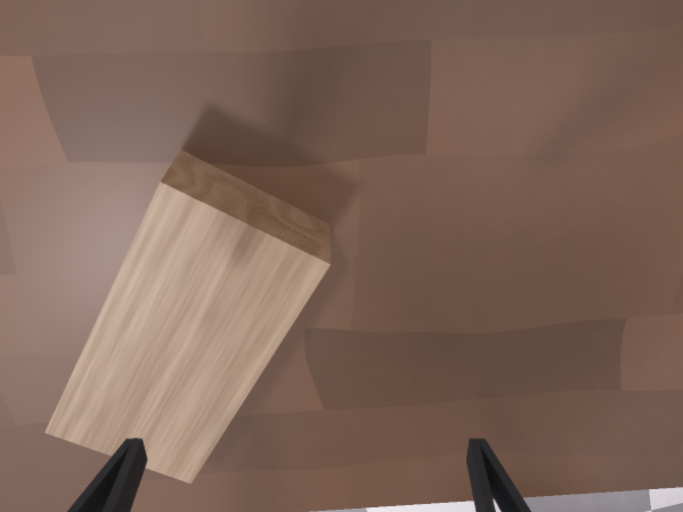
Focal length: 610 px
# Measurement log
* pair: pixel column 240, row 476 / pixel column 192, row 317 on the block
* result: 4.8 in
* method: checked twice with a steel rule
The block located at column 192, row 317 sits 8.7 in from the camera.
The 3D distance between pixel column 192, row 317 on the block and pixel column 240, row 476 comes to 4.8 in.
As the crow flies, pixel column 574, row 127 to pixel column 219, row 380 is 6.5 in.
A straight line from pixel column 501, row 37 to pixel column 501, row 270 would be 3.7 in long.
